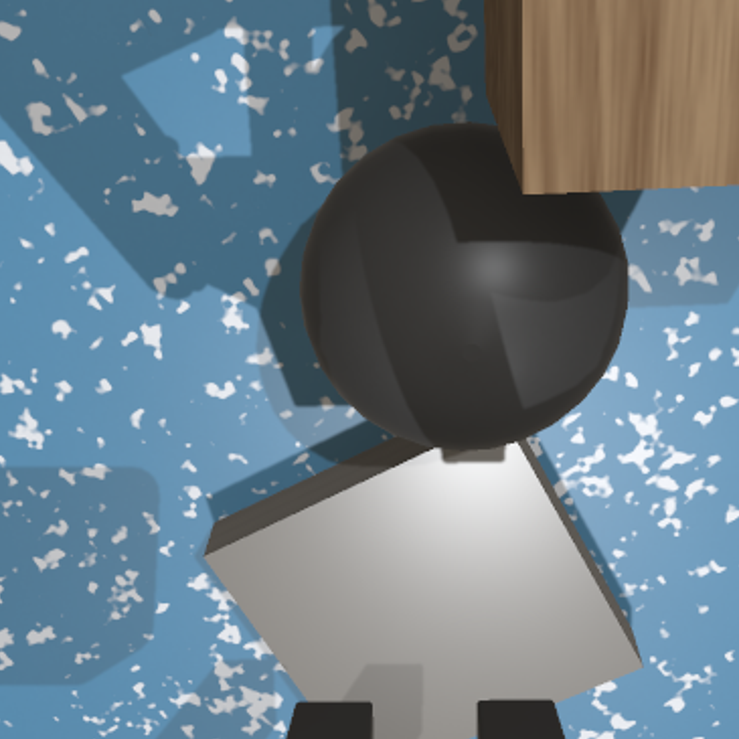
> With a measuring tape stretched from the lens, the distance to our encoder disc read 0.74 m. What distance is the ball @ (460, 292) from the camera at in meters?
0.11 m
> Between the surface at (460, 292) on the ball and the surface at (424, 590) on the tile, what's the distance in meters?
0.07 m
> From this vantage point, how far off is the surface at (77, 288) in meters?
0.15 m
